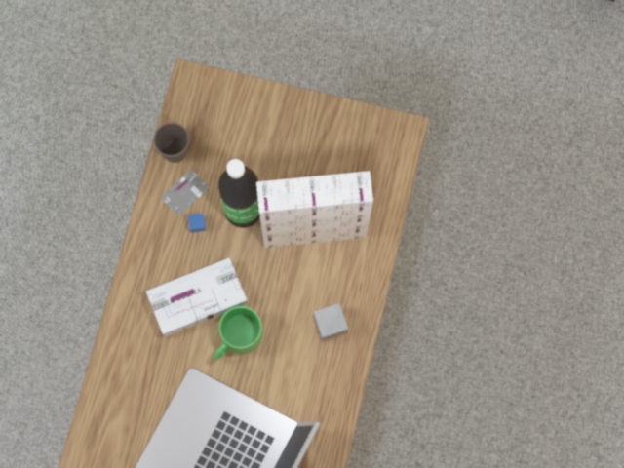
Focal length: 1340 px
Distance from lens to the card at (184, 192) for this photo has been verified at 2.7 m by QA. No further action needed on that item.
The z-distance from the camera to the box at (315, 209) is 2.4 m.
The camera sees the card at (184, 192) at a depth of 2.7 m.
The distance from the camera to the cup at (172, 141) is 2.7 m.
